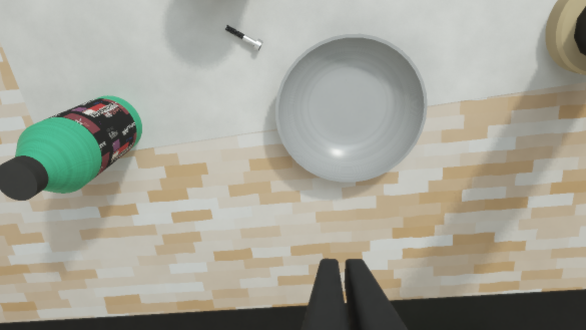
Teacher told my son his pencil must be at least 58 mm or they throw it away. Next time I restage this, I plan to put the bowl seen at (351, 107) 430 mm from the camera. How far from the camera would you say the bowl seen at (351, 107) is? 398 mm
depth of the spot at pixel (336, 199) 442 mm
